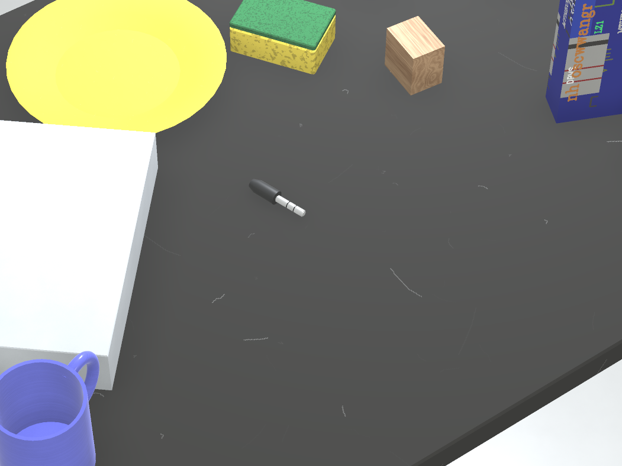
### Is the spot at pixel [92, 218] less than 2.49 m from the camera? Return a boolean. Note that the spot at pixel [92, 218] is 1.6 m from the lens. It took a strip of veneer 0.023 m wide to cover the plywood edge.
True.

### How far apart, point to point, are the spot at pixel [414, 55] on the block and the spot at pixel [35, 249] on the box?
I get 0.4 m.

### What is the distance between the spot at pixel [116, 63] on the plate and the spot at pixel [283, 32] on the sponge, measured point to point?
It comes to 0.16 m.

